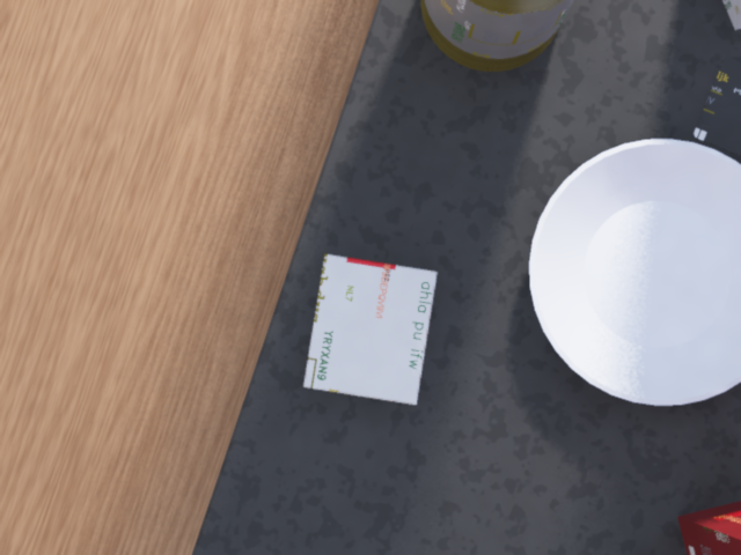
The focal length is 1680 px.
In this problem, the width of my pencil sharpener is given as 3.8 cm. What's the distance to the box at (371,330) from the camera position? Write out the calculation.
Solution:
Real size ≈ 6.7 cm
Endpoints: (314, 320), (426, 338)
Size in pixels = sqrt((426 - 314)^2 + (338 - 320)^2) = 113 px
Distance = focal length * real size / size in pixels = 1680 * 6.7 / 113 = 99.6 cm
